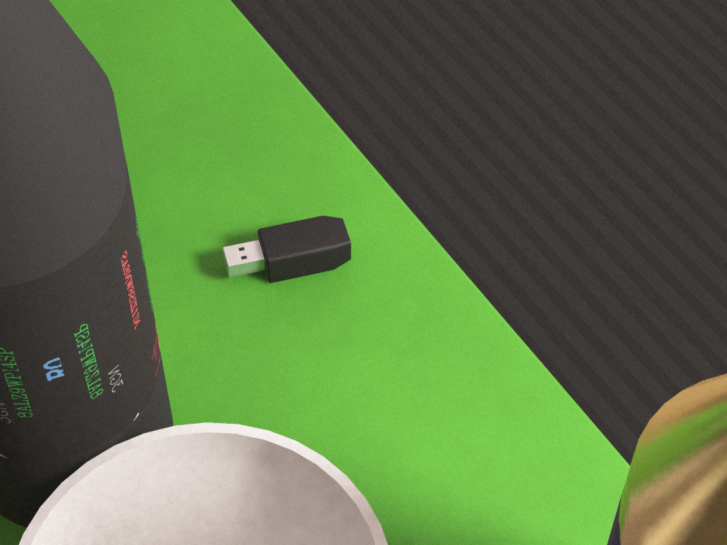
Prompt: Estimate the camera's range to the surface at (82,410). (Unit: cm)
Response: The camera is 37.8 centimetres from the surface at (82,410).

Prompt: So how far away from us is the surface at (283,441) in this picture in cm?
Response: Maybe 39.8 centimetres.

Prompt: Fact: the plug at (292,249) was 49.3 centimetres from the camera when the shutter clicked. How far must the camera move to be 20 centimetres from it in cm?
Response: That would be 29.3 centimetres.

